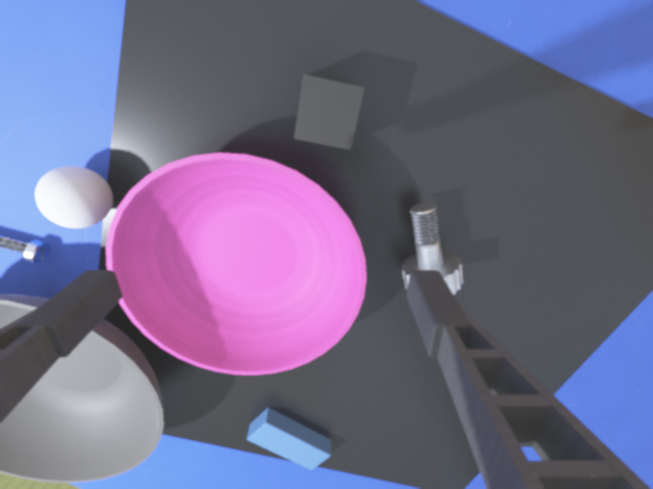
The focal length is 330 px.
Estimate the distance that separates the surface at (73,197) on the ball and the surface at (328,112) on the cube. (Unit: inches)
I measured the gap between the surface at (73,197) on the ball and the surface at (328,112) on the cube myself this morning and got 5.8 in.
5.8 in
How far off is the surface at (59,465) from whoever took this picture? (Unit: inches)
10.8 in
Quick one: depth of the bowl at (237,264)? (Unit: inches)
9.3 in
